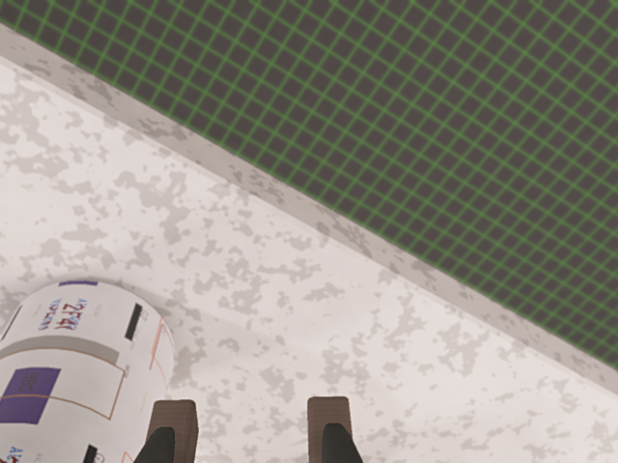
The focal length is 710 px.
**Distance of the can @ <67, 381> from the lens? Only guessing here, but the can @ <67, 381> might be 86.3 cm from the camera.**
25.1 cm

